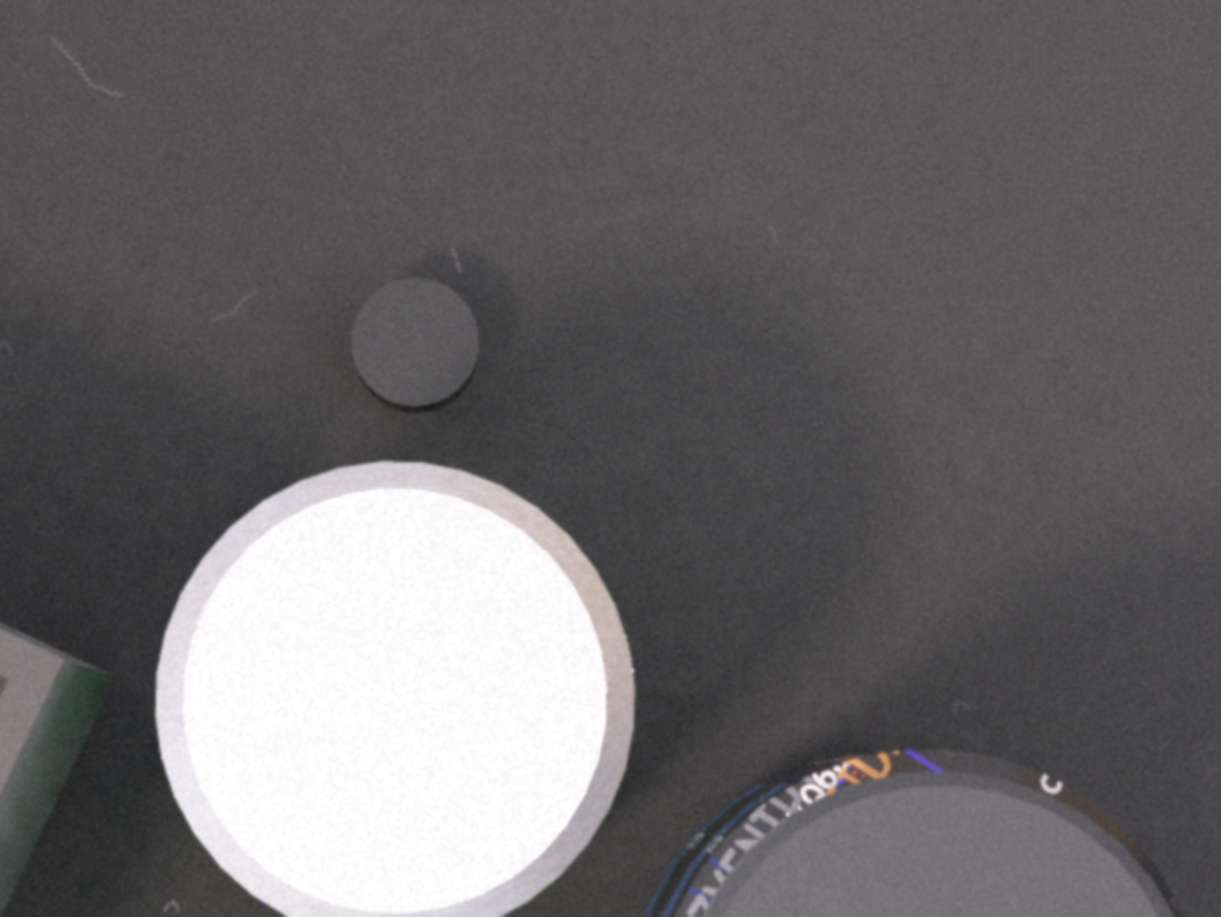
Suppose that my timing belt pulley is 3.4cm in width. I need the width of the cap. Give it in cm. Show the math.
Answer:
Depth ≈ 93.0 cm
Edges: (352, 345), (477, 345)
Size in the image = 477 - 352 = 125 px
Focal length ≈ 5990 px
Physical size = depth * size in the image / focal length = 93.0 * 125 / 5990 = 1.9 cm
